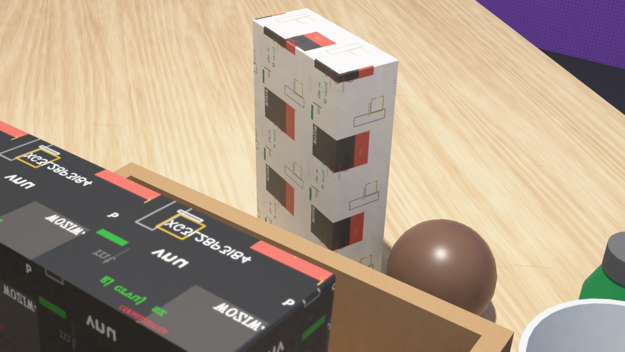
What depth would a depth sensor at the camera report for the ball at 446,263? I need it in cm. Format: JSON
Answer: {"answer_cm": 44}
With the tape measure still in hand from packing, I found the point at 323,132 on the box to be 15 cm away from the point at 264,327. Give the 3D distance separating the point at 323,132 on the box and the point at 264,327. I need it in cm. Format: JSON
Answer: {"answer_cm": 15}
